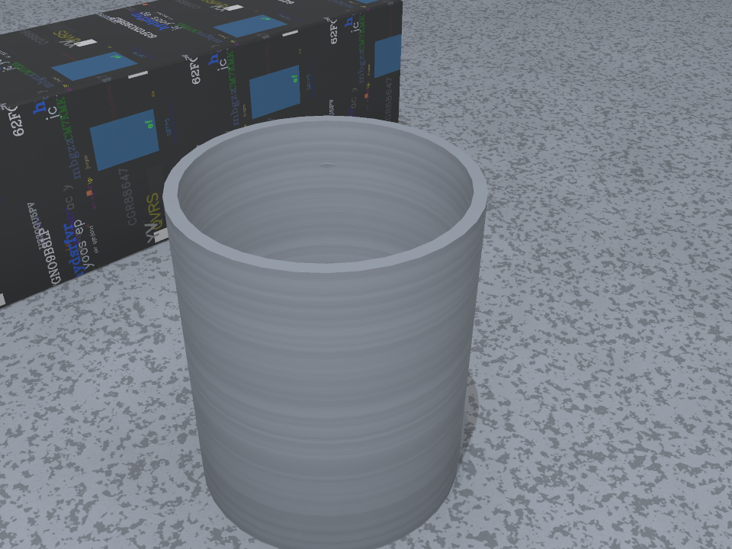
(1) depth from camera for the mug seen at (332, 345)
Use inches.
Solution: 6.1
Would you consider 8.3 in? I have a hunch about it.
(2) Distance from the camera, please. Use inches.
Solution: 6.1
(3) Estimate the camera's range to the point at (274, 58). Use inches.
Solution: 11.9
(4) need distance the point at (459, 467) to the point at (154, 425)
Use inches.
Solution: 3.4
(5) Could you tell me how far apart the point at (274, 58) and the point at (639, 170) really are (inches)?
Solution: 6.6
